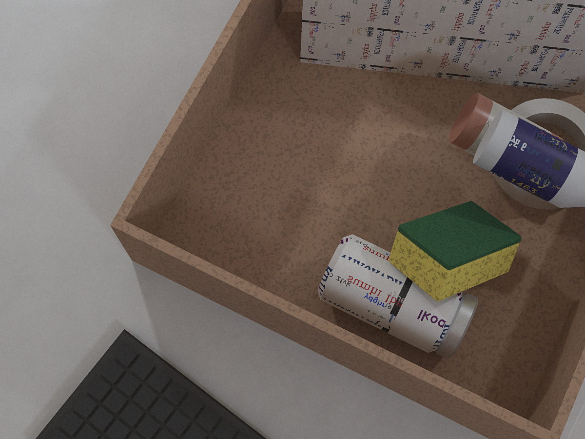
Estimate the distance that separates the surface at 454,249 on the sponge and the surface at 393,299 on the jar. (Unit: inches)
Around 2.8 inches.
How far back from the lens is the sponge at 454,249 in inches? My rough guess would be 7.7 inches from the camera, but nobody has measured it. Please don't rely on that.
Around 31.5 inches.
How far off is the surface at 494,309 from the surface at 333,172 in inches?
Around 7.9 inches.
